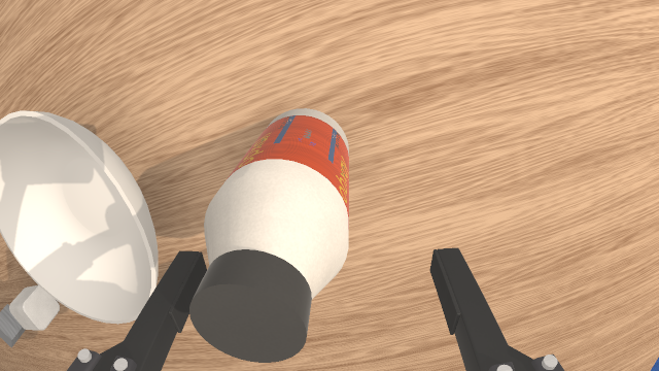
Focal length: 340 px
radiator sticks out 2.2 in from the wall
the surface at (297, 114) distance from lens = 6.4 in
